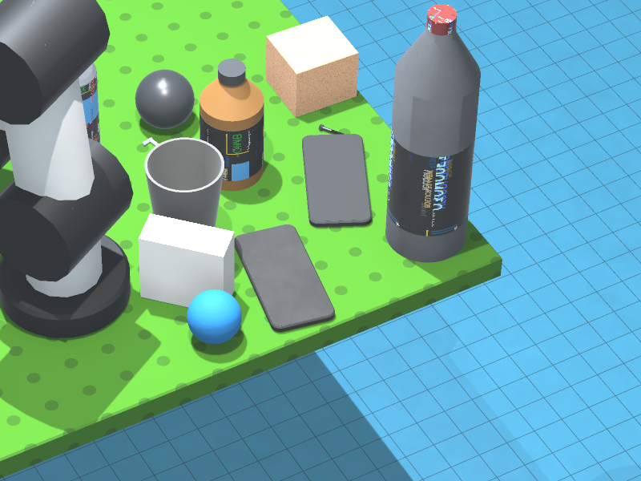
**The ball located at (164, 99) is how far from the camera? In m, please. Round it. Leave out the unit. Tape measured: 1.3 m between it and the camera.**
1.3

